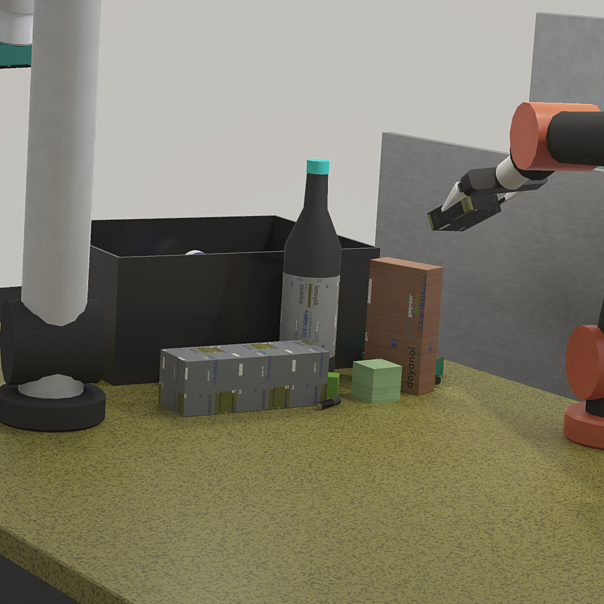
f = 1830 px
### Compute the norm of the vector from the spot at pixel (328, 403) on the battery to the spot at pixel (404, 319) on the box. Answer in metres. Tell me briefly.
Around 0.18 m.

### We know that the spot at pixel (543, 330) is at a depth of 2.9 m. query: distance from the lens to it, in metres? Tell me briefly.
Depth: 2.9 m.

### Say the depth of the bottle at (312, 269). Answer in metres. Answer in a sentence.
That's 2.44 m.

